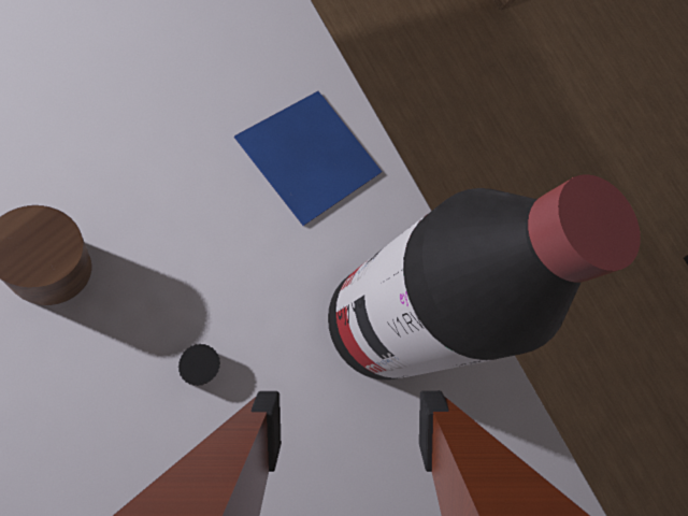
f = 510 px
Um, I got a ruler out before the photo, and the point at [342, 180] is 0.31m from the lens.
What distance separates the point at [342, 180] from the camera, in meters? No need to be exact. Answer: 0.31m
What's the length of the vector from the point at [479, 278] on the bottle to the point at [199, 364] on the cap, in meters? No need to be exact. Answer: around 0.14m
